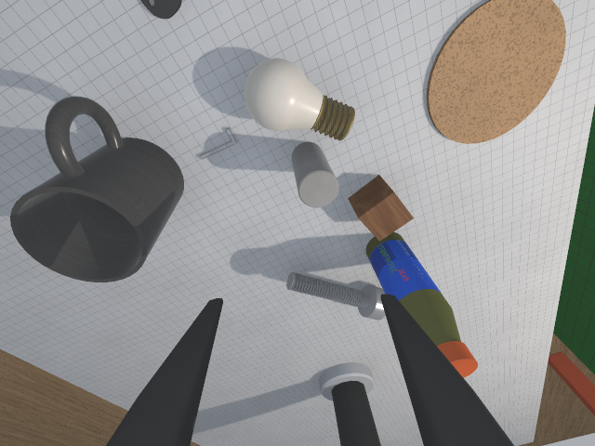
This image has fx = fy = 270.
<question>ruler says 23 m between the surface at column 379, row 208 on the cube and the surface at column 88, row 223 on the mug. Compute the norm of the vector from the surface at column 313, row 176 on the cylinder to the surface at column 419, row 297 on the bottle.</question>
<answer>13.3 cm</answer>
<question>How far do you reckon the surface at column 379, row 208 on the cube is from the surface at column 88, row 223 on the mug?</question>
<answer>23 m can't be right. It looks like about 23 cm.</answer>
